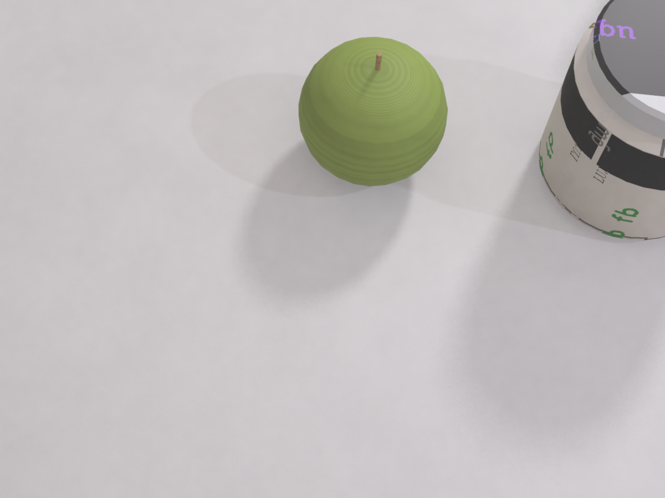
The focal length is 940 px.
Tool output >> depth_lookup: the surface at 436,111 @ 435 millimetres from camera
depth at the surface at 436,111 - 435 millimetres
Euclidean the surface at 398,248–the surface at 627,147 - 118 millimetres
